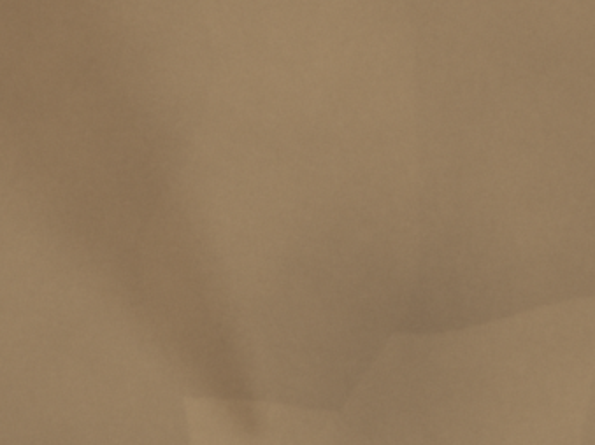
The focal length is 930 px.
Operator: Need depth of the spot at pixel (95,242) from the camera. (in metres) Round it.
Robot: Approximately 0.16 m.
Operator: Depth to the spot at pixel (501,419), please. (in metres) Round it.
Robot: 0.17 m from the camera.
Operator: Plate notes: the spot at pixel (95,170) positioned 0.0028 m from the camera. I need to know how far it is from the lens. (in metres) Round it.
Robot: That 0.0028 m doesn't fit this picture. I'd estimate 0.16 m.
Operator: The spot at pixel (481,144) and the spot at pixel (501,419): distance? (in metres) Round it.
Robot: I get 0.05 m.
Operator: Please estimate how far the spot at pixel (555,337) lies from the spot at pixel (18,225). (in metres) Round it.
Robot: Approximately 0.09 m.
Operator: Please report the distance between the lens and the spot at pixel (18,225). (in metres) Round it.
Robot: Approximately 0.16 m.
